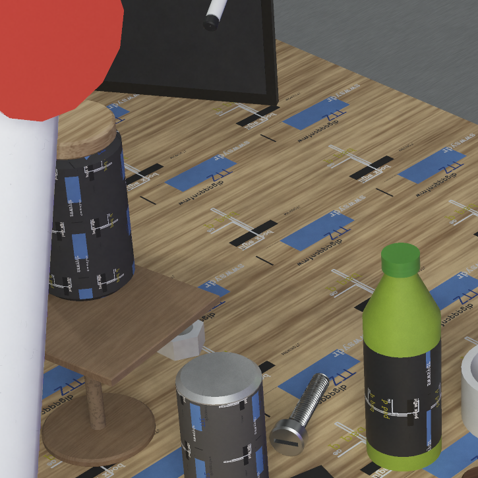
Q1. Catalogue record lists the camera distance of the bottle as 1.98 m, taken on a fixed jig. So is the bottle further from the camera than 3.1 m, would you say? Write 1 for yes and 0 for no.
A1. 0

